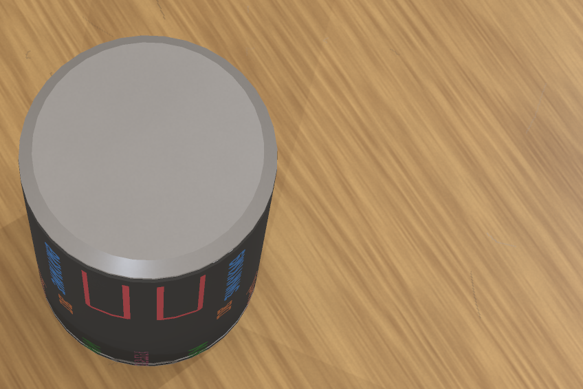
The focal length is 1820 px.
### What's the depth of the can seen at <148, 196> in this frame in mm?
about 511mm

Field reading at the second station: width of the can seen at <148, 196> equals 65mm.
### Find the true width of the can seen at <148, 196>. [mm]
65mm

